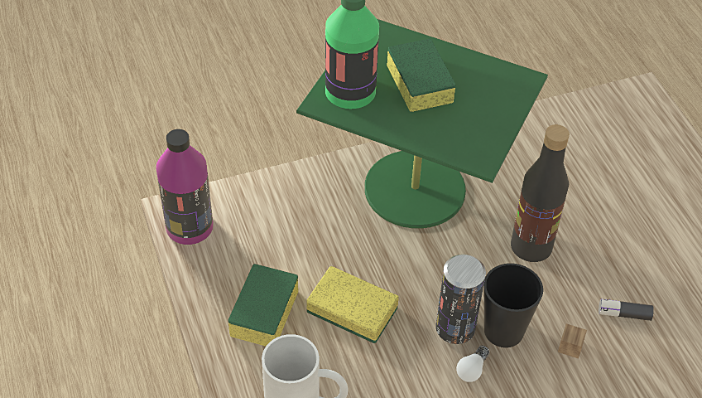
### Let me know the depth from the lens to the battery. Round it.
Approx. 1.5 m.

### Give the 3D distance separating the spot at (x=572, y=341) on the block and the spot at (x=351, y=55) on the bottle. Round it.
Approx. 0.5 m.

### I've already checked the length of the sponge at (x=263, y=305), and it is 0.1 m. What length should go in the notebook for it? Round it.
0.1 m.

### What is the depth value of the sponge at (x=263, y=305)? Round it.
Approx. 1.4 m.

